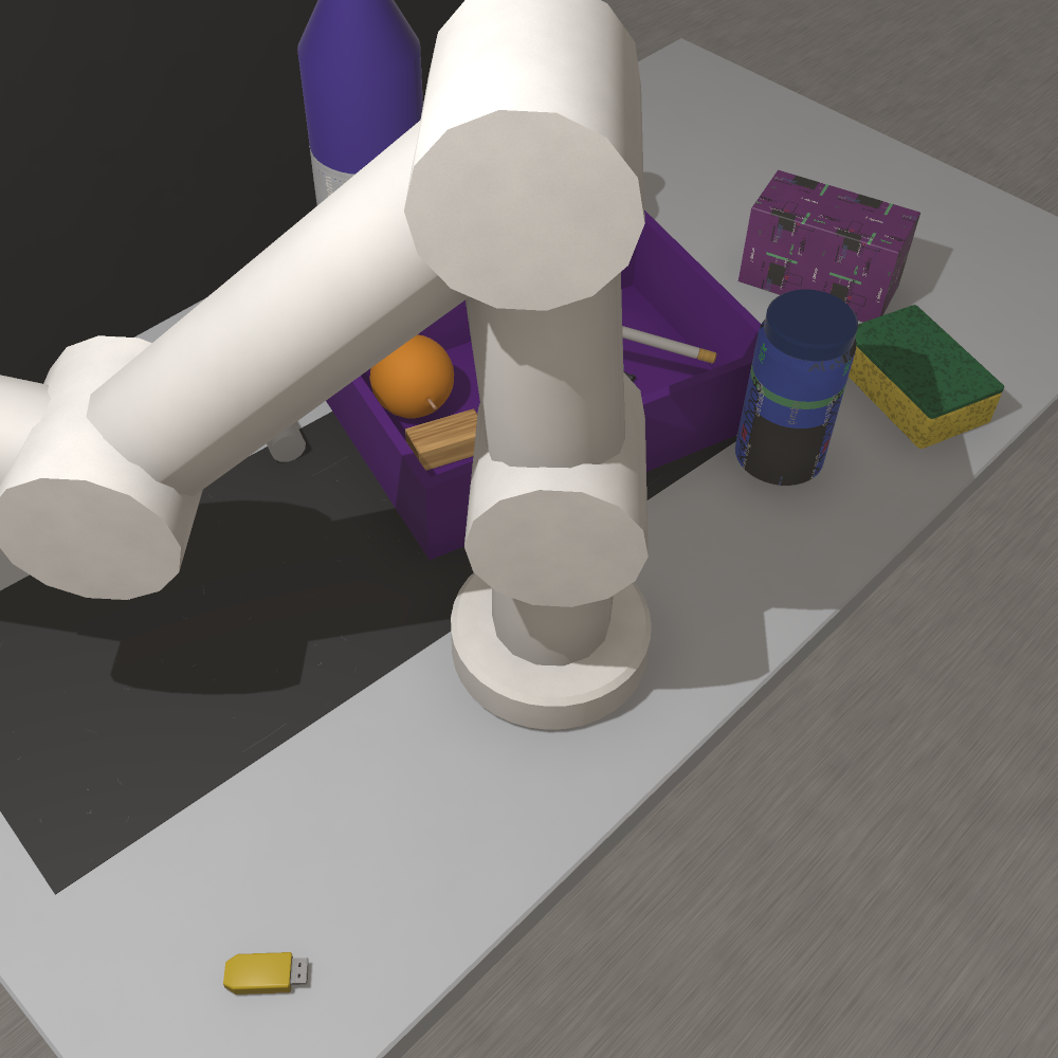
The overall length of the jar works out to 146 mm.
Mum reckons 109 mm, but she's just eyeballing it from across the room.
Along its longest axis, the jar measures 146 mm.
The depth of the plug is 698 mm.
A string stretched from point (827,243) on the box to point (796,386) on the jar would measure 228 mm.
